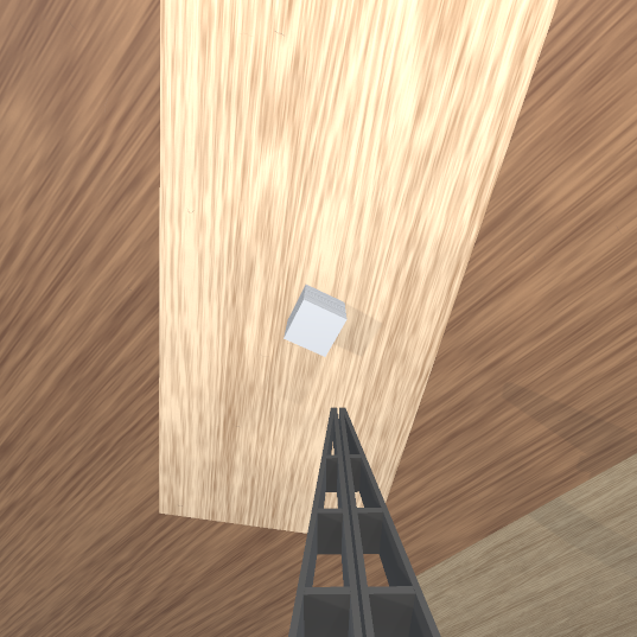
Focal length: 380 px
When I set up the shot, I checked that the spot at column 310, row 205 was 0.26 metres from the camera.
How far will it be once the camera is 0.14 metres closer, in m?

It works out to 0.12 metres.

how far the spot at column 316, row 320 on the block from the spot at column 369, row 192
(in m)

Straight line: 0.09 metres.

